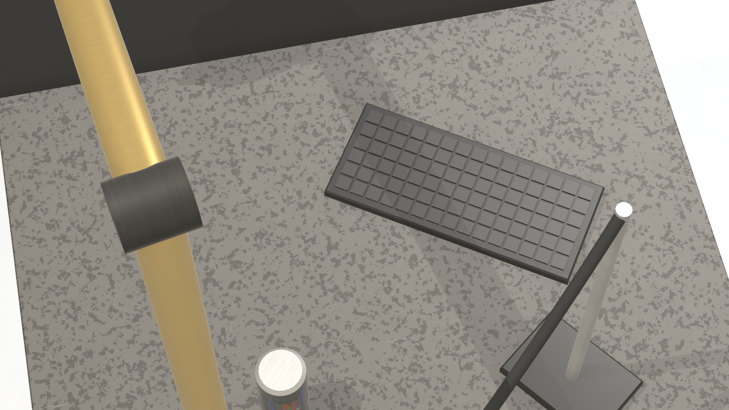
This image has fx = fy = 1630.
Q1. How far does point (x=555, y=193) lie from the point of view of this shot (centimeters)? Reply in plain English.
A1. In camera coordinates, point (x=555, y=193) has a depth of 189 cm.

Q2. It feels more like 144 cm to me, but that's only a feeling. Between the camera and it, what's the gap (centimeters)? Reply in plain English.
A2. The z-distance from the camera to point (x=555, y=193) is 189 cm.

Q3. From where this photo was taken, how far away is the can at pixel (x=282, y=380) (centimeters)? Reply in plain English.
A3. The depth of the can at pixel (x=282, y=380) is 167 cm.

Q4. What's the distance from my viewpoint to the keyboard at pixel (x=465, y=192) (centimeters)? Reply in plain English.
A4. Measured from the camera, the keyboard at pixel (x=465, y=192) is 189 cm away.

